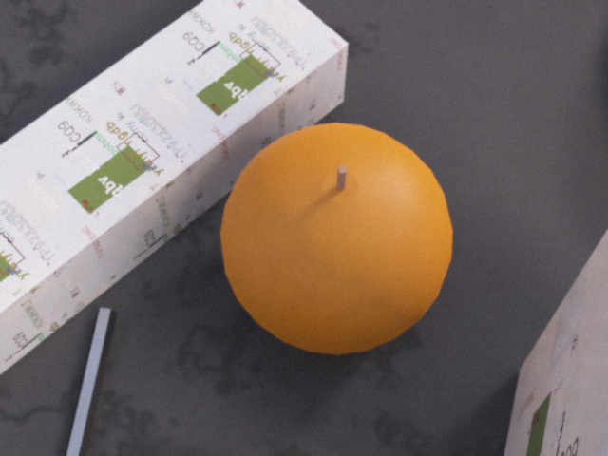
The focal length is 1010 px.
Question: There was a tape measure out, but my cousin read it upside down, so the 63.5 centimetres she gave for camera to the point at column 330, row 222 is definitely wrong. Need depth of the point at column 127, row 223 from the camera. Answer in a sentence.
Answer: The camera is 31.7 centimetres from the point at column 127, row 223.

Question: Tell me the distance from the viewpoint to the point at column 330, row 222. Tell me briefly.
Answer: 27.9 centimetres.

